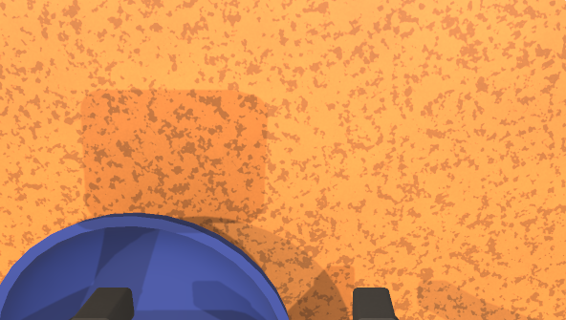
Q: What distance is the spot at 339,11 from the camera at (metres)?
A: ~0.157m
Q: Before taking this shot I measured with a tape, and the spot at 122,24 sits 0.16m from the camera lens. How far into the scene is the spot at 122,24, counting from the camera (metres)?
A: 0.16m
